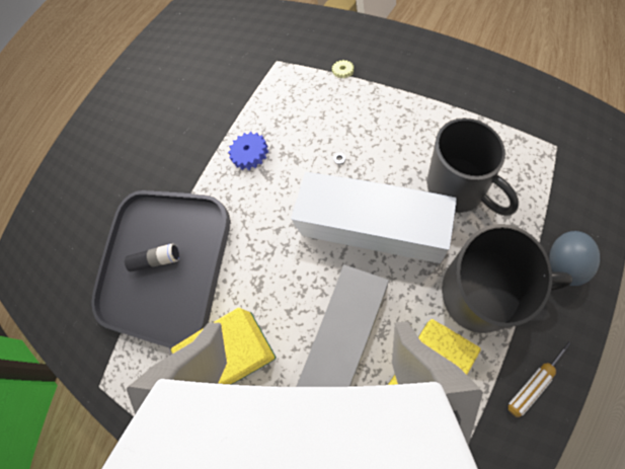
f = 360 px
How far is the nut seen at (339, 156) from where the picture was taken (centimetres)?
42
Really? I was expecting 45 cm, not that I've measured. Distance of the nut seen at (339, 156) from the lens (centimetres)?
42
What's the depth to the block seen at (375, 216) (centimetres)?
33
